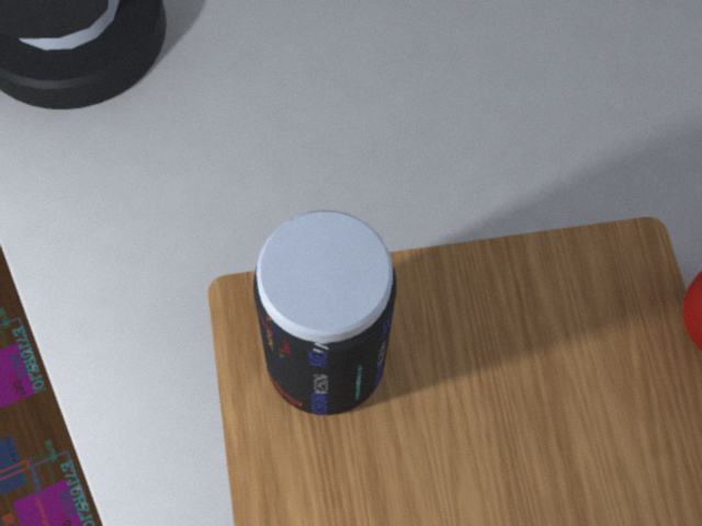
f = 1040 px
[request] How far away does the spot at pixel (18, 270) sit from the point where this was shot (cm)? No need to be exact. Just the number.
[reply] 70
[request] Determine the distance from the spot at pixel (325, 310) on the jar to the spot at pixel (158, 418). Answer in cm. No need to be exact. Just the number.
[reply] 19
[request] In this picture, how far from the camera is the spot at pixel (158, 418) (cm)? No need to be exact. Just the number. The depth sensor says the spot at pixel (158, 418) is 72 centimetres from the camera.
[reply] 72
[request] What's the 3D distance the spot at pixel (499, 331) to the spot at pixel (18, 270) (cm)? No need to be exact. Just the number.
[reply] 35
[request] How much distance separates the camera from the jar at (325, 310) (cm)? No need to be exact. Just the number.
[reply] 58
